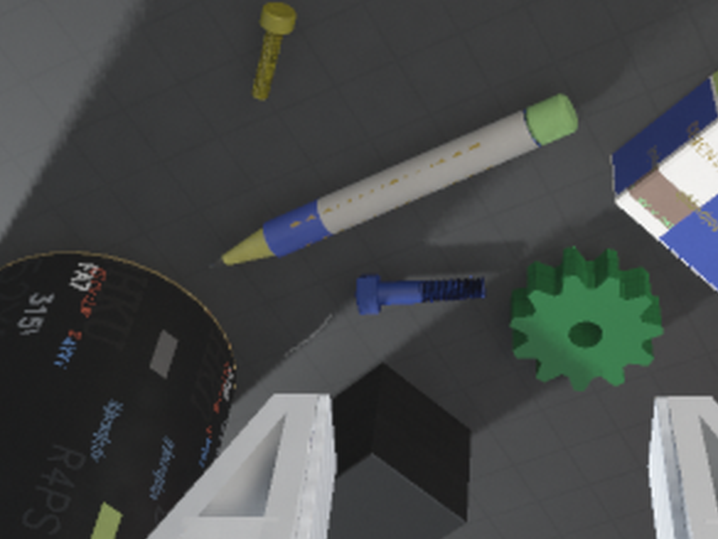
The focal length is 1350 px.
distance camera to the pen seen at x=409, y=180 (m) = 0.318
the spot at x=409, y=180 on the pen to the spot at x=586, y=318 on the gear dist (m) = 0.058
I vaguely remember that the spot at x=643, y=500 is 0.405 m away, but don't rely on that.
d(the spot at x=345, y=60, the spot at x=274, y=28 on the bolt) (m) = 0.02
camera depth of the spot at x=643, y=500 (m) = 0.389
